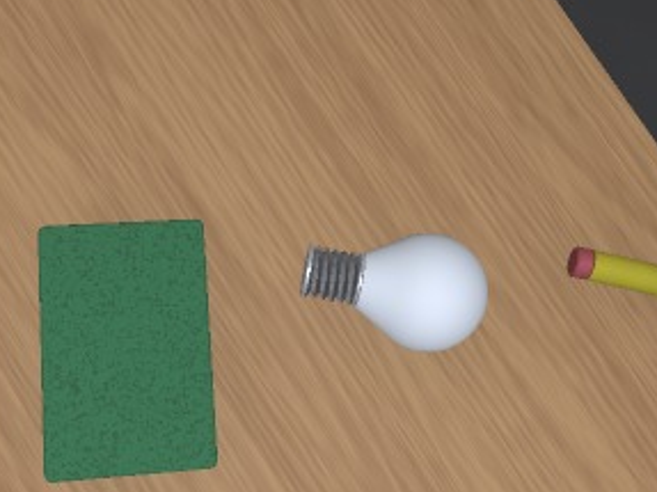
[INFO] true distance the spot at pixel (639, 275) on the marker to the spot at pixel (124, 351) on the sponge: 10.1 inches
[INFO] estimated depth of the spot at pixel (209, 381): 15.1 inches
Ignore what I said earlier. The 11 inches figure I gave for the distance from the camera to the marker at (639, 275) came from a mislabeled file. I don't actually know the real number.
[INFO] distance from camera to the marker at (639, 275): 17.1 inches
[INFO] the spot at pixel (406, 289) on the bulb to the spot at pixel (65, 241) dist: 6.1 inches
